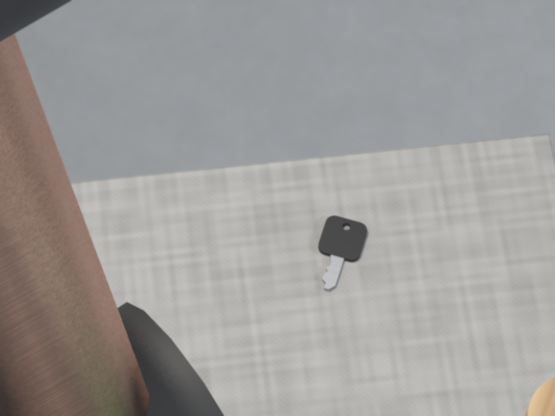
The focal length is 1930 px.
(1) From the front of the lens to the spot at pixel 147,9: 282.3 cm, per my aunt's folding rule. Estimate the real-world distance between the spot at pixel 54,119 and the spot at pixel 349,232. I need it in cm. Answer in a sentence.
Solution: The straight-line distance between the spot at pixel 54,119 and the spot at pixel 349,232 is 144.8 cm.
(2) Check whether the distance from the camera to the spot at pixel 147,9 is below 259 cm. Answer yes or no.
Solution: no
